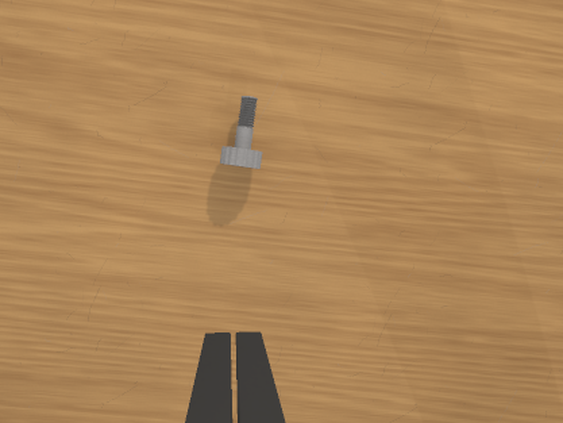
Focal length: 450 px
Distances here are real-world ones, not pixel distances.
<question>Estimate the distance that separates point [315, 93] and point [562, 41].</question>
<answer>about 12.8 cm</answer>
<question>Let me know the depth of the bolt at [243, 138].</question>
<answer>about 20.6 cm</answer>
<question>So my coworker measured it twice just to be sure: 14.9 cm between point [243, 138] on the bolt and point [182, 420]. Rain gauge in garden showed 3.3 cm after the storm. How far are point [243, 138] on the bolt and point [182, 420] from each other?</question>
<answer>14.9 cm</answer>
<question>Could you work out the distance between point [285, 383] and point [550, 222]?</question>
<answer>about 16.3 cm</answer>
